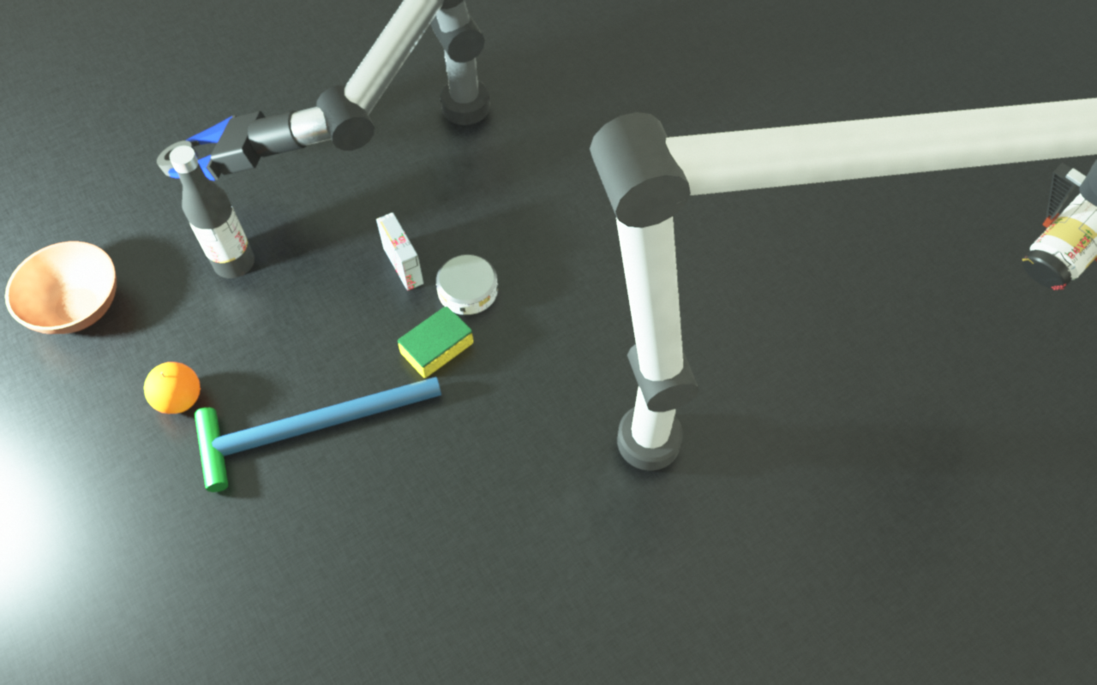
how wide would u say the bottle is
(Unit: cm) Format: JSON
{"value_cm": 5.8}

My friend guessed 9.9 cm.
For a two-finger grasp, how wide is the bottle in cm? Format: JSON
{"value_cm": 5.8}

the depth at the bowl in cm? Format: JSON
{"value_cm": 138.9}

